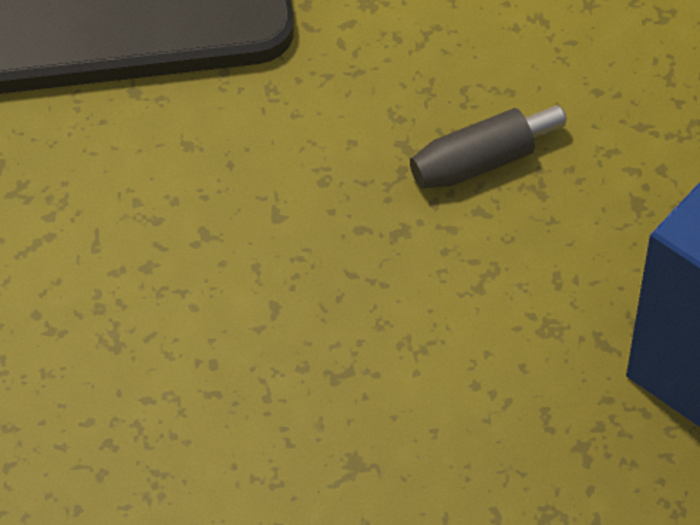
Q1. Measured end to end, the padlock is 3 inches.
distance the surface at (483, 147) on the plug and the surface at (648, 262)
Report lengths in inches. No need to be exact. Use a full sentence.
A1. Going straight from the surface at (483, 147) on the plug to the surface at (648, 262) covers 3 inches.

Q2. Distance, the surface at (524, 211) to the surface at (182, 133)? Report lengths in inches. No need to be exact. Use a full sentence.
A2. Between the surface at (524, 211) and the surface at (182, 133), the distance is 3 inches.

